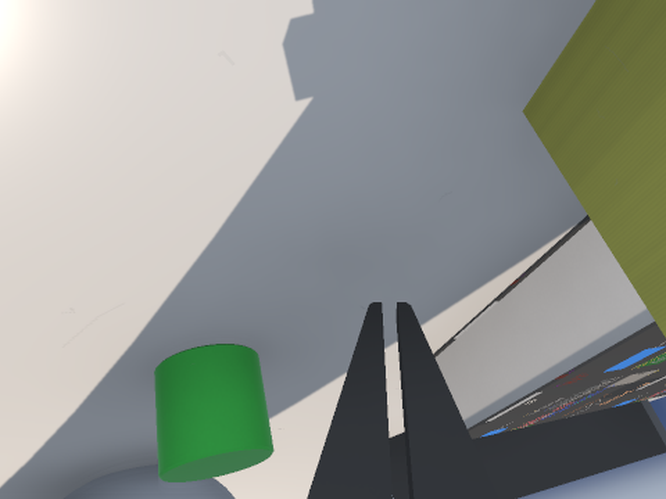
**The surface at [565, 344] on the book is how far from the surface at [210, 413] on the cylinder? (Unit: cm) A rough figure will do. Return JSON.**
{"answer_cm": 11}

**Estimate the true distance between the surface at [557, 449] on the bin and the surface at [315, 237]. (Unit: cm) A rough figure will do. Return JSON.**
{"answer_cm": 26}

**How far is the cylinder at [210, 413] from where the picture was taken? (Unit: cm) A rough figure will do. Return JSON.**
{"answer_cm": 14}

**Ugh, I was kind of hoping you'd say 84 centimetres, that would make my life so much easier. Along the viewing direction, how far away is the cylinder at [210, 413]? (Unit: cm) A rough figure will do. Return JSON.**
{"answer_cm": 14}

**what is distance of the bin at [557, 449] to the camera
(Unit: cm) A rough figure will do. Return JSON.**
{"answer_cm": 29}

